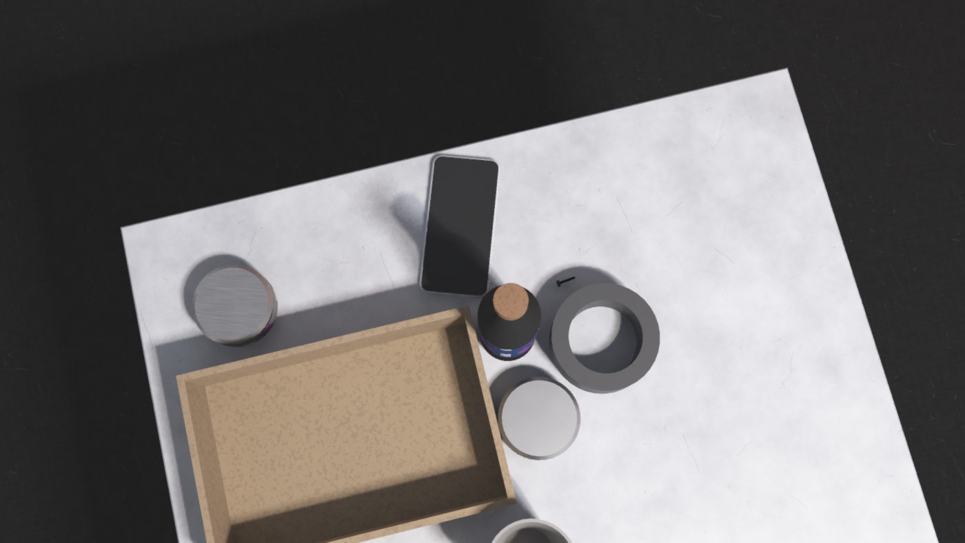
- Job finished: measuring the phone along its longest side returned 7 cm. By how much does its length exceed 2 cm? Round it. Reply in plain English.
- That would be 5 cm.
